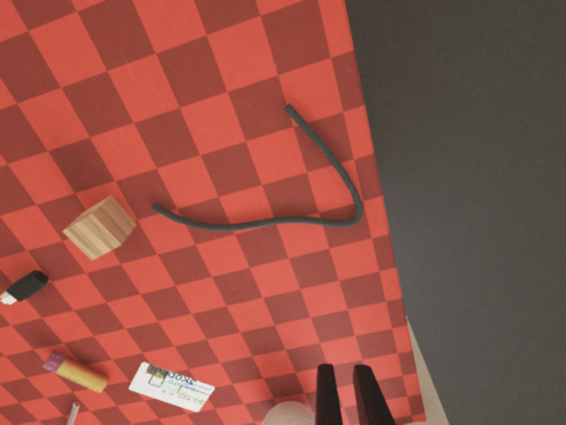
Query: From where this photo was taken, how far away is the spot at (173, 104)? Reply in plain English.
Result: Looks like 24.9 cm.
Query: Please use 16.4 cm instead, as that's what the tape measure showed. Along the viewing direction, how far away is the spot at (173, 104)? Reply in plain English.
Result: The stated value is 16.4 cm.
